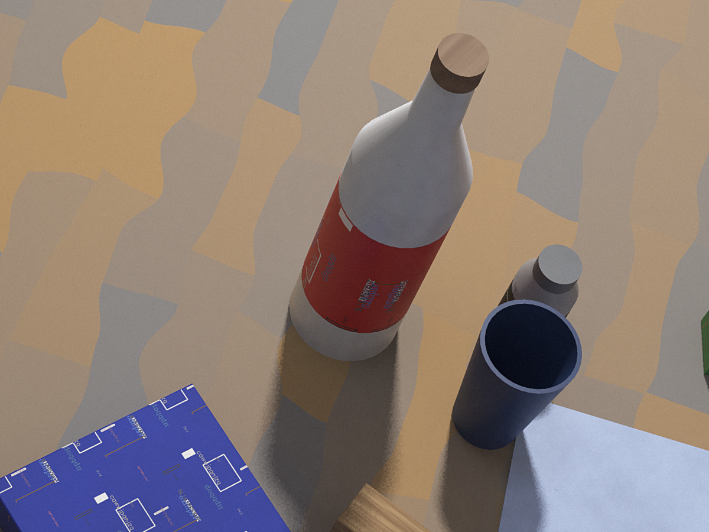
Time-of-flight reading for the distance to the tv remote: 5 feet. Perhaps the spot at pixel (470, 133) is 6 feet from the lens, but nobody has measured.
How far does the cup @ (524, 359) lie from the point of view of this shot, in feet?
5 feet.
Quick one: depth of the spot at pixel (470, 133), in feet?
5 feet.
